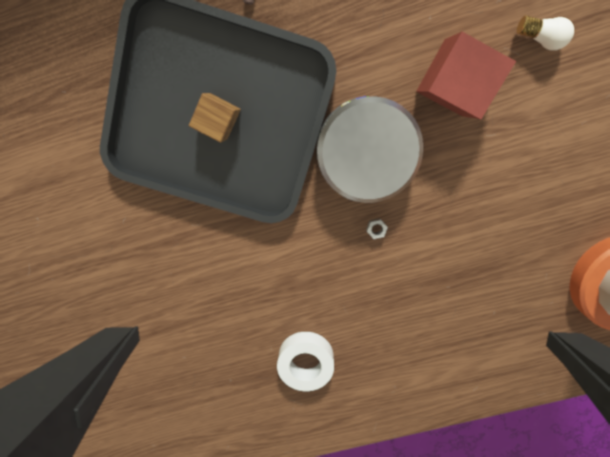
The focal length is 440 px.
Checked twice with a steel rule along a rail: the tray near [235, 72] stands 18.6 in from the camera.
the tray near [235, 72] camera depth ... 18.6 in
